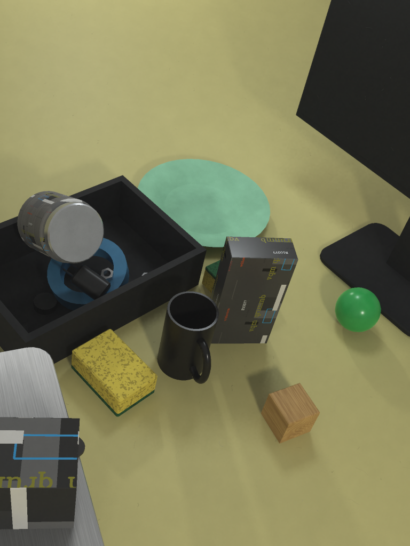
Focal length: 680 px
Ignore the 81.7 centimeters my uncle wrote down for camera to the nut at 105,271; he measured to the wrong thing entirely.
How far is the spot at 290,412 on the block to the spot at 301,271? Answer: 31.5 centimeters
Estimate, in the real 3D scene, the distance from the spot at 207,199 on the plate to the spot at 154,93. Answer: 34.5 centimeters
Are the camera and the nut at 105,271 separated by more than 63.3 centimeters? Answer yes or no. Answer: Yes
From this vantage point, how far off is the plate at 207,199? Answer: 117.9 centimeters
